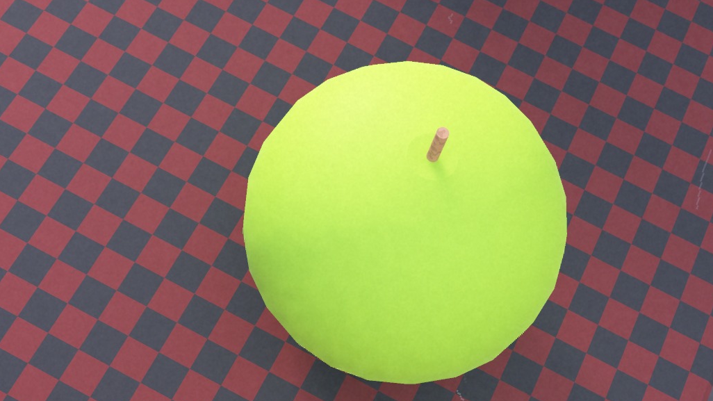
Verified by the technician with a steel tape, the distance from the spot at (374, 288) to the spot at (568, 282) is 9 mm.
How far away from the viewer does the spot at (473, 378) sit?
26 centimeters
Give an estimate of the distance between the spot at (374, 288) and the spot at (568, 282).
Roughly 9 centimeters. The 9 mm figure must have the wrong number or unit.
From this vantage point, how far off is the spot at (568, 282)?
28 centimeters
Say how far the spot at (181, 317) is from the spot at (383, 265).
7 centimeters
